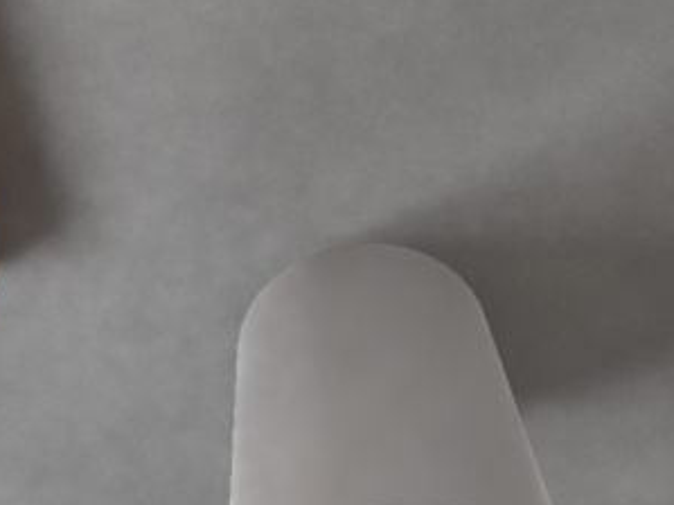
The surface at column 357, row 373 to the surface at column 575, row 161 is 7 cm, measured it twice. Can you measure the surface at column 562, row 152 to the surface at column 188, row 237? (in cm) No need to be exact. Straight line: 8 cm.
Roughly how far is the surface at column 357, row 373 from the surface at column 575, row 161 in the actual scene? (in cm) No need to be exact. The answer is 7 cm.
